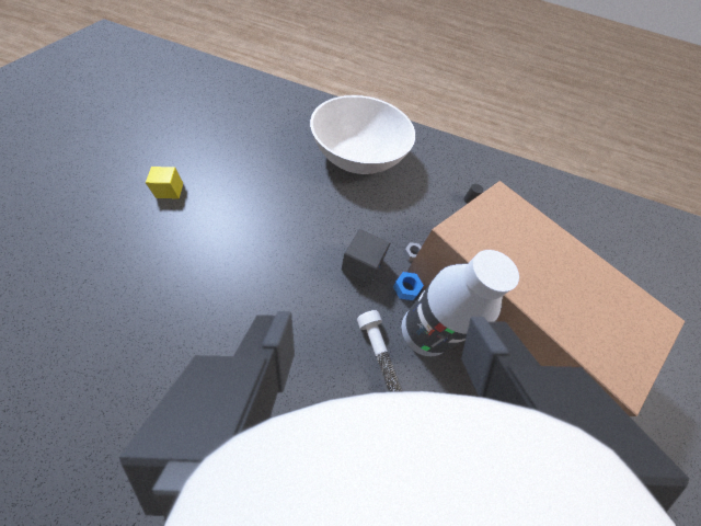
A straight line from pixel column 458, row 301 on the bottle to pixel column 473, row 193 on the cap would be 229 millimetres long.
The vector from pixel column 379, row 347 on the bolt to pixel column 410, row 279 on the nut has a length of 87 millimetres.
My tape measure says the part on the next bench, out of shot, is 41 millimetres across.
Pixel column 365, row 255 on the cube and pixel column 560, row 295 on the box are 169 millimetres apart.
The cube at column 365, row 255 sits 289 millimetres from the camera.
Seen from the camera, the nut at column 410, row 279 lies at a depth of 315 millimetres.
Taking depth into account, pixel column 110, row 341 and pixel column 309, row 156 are 307 millimetres apart.
